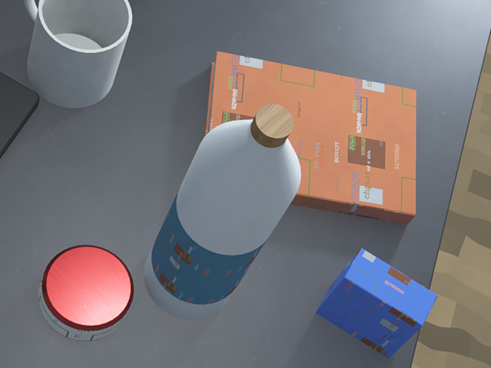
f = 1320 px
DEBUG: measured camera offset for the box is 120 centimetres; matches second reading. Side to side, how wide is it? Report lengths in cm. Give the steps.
Distance from the camera = 120.0 cm (from the question)
Opposite edges: (336, 278), (417, 329)
Size in pixels = sqrt((417 - 336)^2 + (329 - 278)^2) = 96 px
Actual size = distance from the camera * size in pixels / focal length = 120.0 * 96 / 1320 = 8.7 cm
